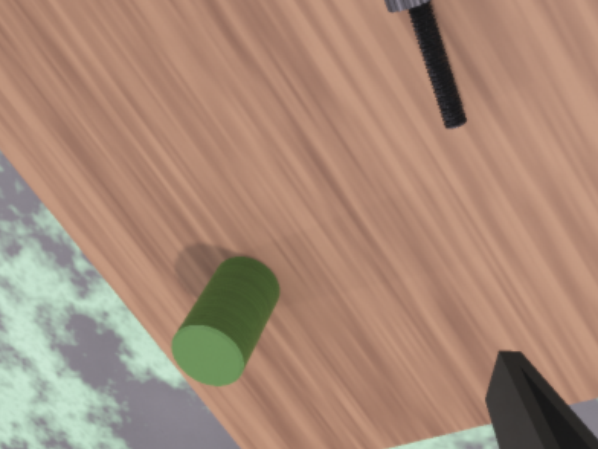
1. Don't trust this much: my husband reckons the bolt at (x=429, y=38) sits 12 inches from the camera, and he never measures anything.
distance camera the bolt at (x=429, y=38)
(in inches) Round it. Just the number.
10
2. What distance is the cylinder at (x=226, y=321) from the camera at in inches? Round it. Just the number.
11
